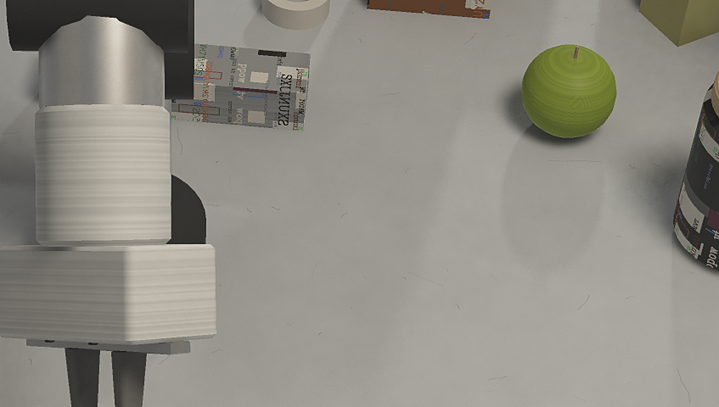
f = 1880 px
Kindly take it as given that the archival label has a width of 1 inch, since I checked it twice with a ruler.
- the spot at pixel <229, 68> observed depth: 53.2 inches
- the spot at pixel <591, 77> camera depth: 52.7 inches
